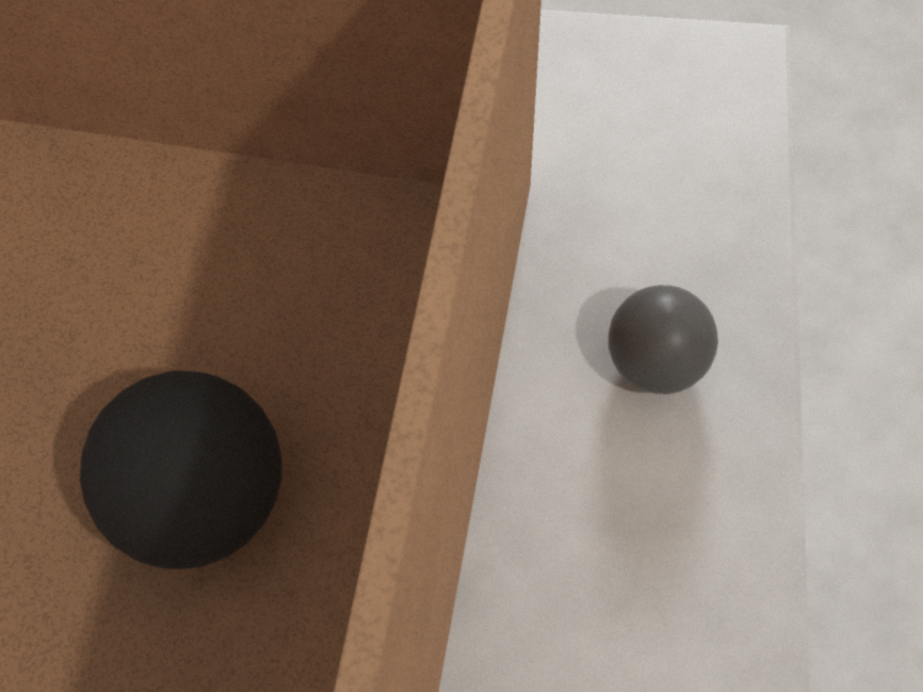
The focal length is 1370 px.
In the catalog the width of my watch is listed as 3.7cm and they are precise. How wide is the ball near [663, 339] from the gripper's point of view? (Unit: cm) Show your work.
Depth ≈ 42.5 cm
Opposite edges: (608, 339), (717, 339)
Size in pixels = 717 − 608 = 109 px
Physical size = depth × size in pixels / focal length = 42.5 × 109 / 1370 = 3.4 cm
